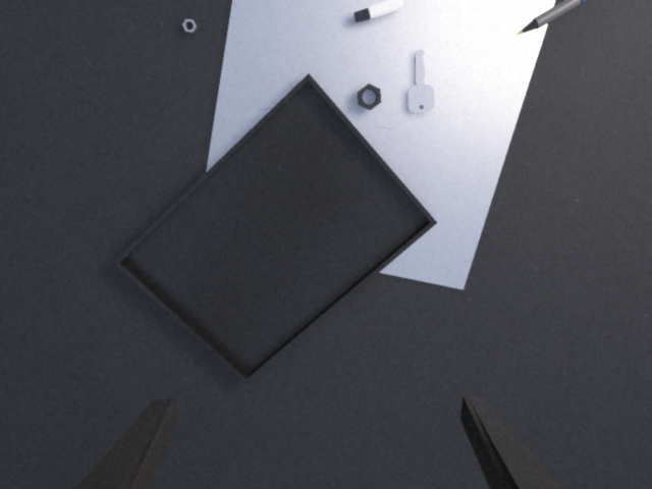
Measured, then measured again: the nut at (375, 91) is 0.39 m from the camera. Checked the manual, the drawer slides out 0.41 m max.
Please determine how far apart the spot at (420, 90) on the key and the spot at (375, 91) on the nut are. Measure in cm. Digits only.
4
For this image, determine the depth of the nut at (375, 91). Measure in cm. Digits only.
39
